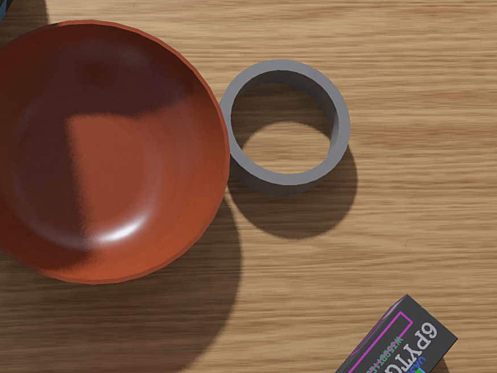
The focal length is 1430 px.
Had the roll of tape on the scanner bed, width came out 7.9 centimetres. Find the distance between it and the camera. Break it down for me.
Physical span ≈ 7.9 cm (given)
Edges: (228, 135), (349, 117)
Apparent span = √((349 - 228)² + (135 - 117)²) = 122 px
Distance = focal length · physical span / apparent span = 1430 · 7.9 / 122 = 92.6 cm
